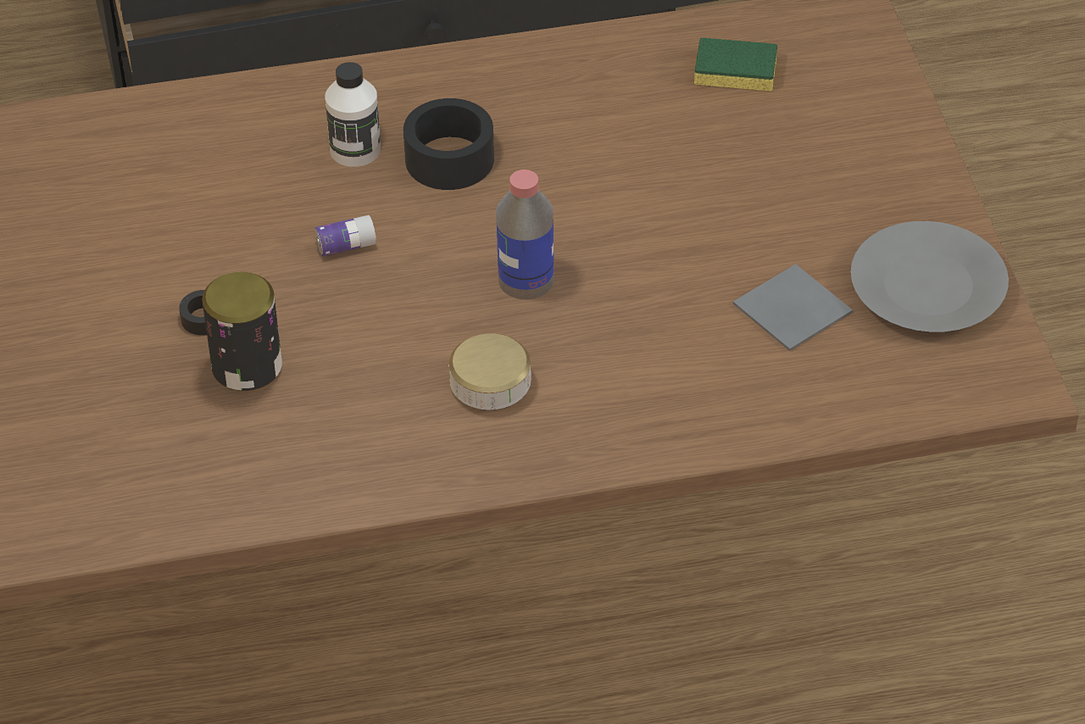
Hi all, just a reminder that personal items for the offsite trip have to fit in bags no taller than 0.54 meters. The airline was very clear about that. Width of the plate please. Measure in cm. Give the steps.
Distance from the camera: about 299.1 cm
Opposite edges: (851, 276), (1007, 276)
Size in pixels = 1007 - 851 = 156 px
Focal length: about 2770 px
Actual size = distance from the camera * size in pixels / focal length = 299.1 * 156 / 2770 = 16.8 cm
